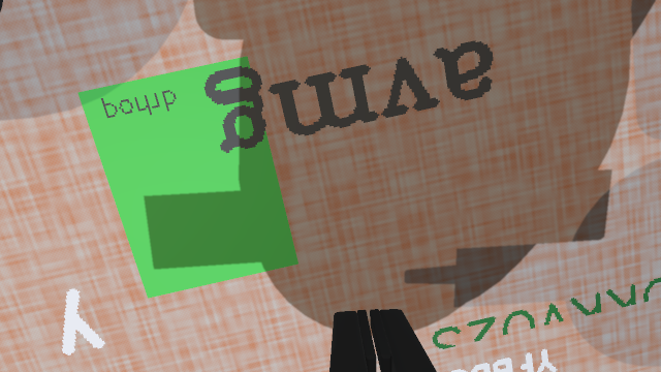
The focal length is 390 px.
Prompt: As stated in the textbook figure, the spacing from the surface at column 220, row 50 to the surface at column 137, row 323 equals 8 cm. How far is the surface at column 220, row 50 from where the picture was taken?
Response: The depth is 9.9 cm.

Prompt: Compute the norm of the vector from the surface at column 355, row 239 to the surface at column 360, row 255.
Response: It comes to 0.5 cm.

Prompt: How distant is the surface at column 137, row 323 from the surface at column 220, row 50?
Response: From what you told me, 8 cm.

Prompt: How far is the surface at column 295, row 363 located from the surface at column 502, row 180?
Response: It comes to 8.1 cm.

